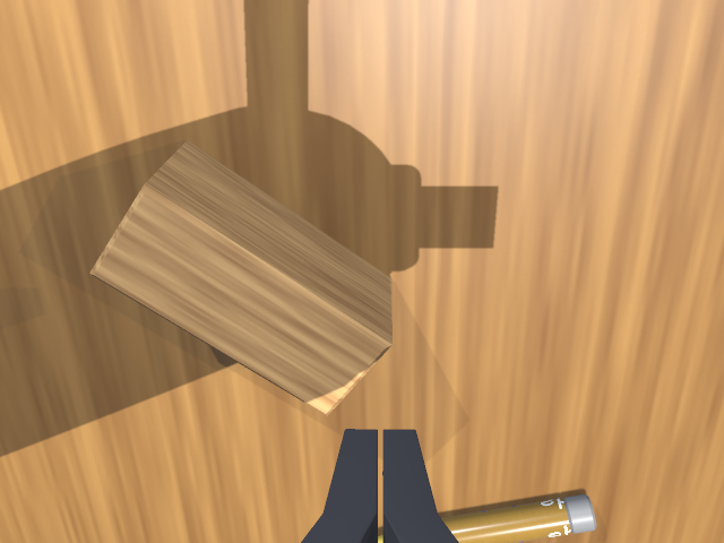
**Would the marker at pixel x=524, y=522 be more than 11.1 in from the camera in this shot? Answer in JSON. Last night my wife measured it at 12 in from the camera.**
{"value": true}

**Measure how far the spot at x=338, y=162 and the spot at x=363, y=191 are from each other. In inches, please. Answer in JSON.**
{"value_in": 0.6}

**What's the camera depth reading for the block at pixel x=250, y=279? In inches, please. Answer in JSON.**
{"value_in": 8.3}

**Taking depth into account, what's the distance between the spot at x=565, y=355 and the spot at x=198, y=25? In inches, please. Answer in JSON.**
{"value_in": 7.5}

